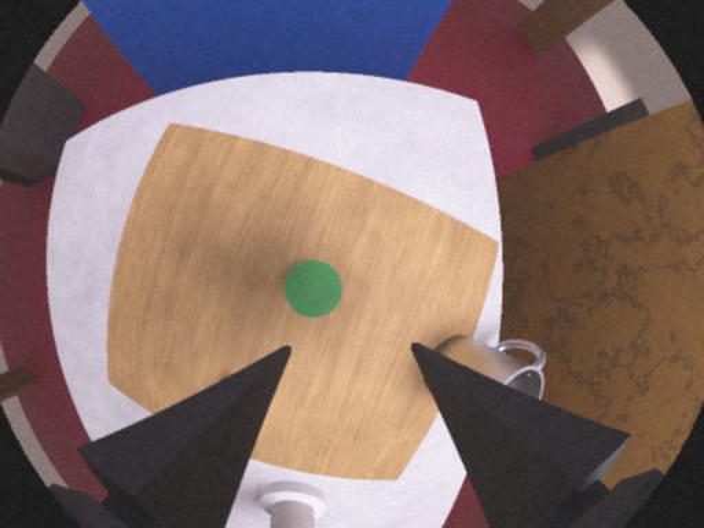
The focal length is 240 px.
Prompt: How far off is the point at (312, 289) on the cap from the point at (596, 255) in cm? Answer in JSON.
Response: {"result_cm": 51}

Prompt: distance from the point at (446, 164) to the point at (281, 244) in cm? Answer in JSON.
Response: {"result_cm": 19}

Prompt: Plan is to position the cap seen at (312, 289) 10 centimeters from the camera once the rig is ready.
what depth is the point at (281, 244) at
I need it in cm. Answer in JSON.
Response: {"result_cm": 20}

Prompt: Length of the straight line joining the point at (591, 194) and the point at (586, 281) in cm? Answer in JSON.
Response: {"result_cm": 17}

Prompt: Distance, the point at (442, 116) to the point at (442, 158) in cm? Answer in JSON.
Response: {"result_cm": 6}

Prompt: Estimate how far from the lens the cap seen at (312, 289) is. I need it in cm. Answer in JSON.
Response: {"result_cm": 19}

